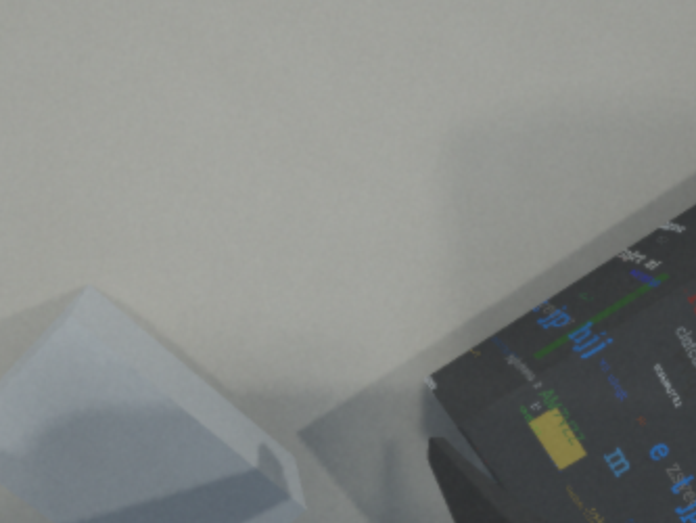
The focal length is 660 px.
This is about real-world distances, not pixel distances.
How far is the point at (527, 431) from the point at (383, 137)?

Approximately 0.063 m.

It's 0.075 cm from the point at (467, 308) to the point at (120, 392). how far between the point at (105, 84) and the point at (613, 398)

Approximately 0.112 m.

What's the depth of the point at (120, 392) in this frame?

Approximately 0.117 m.

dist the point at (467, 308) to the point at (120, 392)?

I think there's been a mix-up: it looks like 0.075 m, not 0.075 cm.

